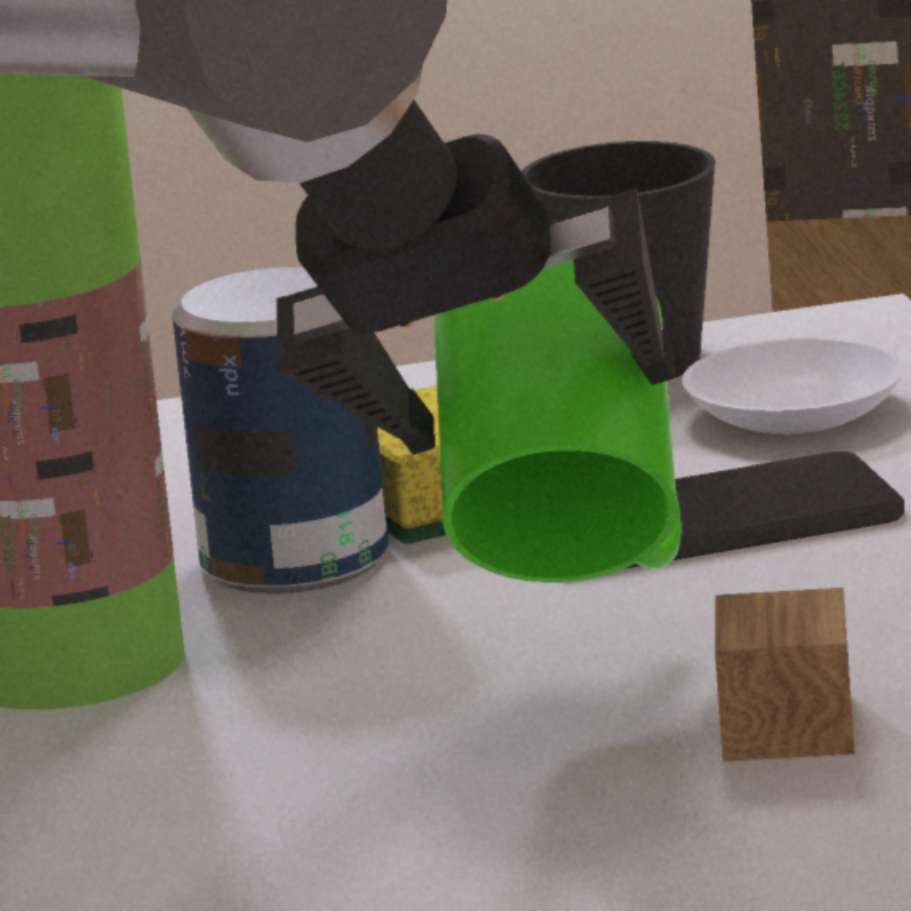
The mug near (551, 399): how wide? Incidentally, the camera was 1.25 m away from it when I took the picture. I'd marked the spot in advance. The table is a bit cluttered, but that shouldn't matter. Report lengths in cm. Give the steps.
Distance ≈ 125.0 cm (your figure)
Opposite edges: (439, 434), (668, 411)
Apparent span = √((668 − 439)² + (434 − 411)²) = 230 px
Focal length ≈ 4850 px
Physical span = distance × apparent span ÷ focal length = 125.0 × 230 ÷ 4850 = 5.9 cm
